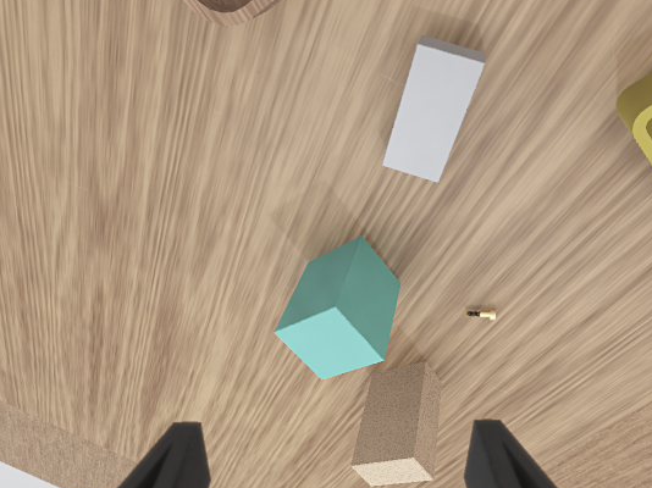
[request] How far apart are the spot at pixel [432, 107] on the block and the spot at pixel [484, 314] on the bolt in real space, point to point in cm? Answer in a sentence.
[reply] The distance from the spot at pixel [432, 107] on the block to the spot at pixel [484, 314] on the bolt is 18.7 cm.
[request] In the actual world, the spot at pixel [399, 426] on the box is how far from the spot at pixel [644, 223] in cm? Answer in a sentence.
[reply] The Euclidean distance from the spot at pixel [399, 426] on the box to the spot at pixel [644, 223] measures 24.8 cm.
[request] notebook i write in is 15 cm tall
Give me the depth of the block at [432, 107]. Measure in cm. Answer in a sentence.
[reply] The camera sees the block at [432, 107] at a depth of 25.9 cm.
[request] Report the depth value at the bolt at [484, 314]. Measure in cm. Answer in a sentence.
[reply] Relative to the camera, the bolt at [484, 314] sits at a depth of 36.4 cm.
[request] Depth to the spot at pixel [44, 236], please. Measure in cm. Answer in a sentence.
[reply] The distance from the camera to the spot at pixel [44, 236] is 47.4 cm.
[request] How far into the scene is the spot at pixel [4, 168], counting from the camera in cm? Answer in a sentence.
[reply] Seen from the camera, the spot at pixel [4, 168] lies at a depth of 43 cm.
